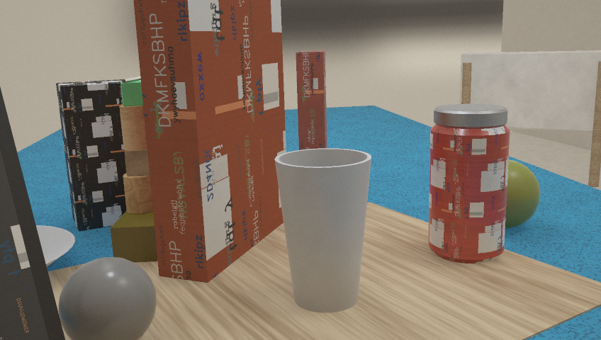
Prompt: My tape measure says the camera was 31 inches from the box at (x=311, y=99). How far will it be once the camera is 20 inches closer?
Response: 11 inches.

